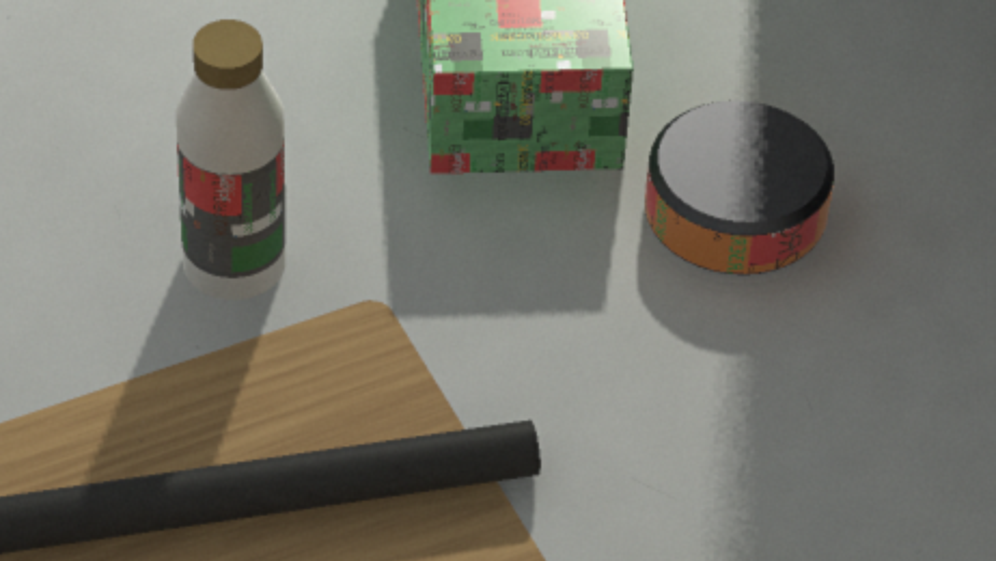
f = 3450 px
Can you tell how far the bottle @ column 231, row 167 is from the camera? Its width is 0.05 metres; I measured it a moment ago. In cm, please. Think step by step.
Real size ≈ 5.0 cm, as given
Opposite edges: (178, 160), (284, 158)
Size in pixels = √((284 − 178)² + (160 − 158)²) = 106 px
Depth = focal length × real size ÷ size in pixels = 3450 × 5.0 ÷ 106 = 162.7 cm
